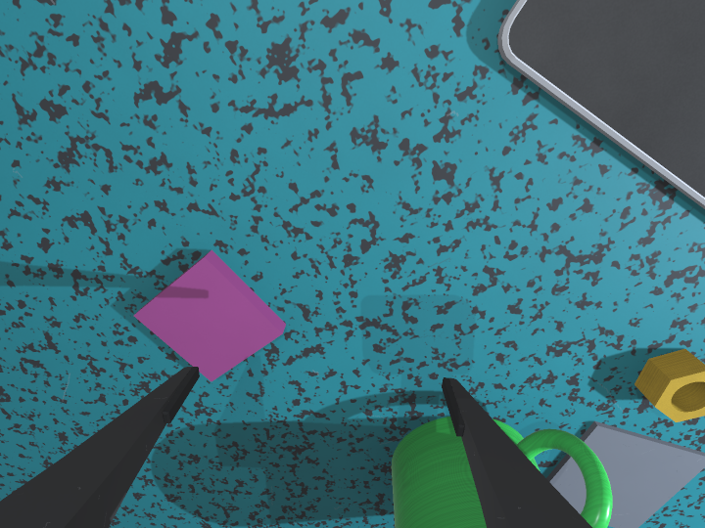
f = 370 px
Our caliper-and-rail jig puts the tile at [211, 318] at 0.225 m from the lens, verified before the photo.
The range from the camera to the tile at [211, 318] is 0.225 m.
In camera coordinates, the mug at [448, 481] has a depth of 0.224 m.
